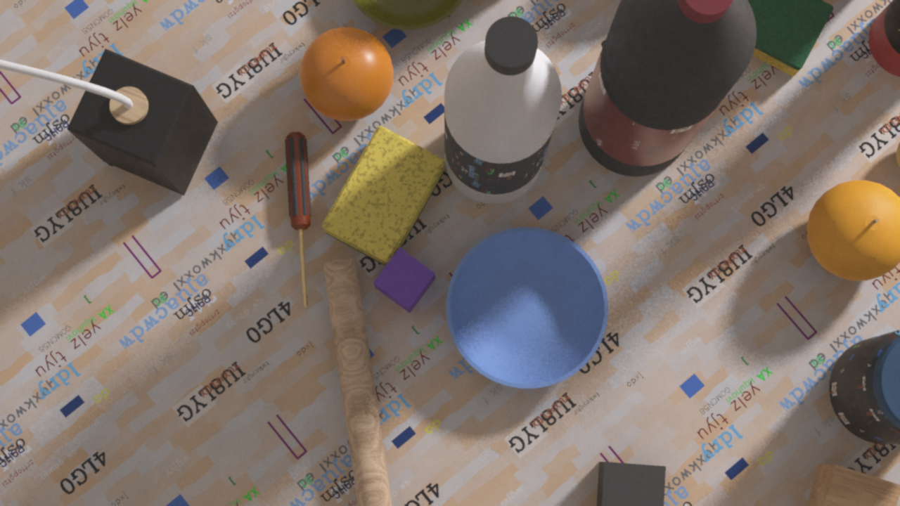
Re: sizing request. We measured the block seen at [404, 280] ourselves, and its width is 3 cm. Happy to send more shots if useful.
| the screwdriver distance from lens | 90 cm. |
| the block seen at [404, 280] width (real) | 3 cm. |
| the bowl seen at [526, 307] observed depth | 90 cm. |
